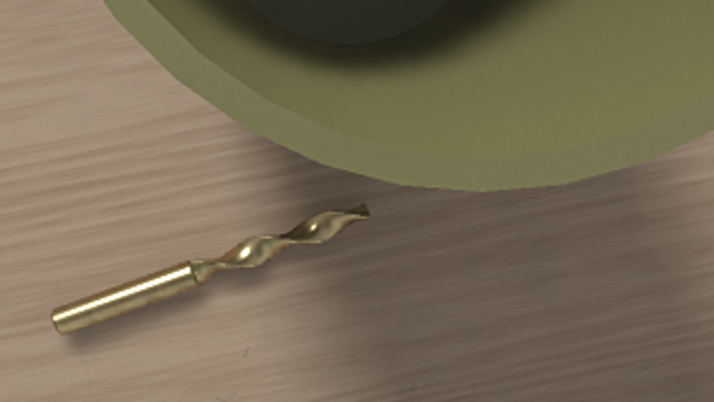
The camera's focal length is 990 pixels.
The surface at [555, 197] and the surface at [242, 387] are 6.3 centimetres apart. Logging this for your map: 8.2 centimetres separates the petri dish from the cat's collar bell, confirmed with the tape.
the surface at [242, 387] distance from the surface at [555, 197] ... 6.3 centimetres
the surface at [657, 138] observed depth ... 8 centimetres
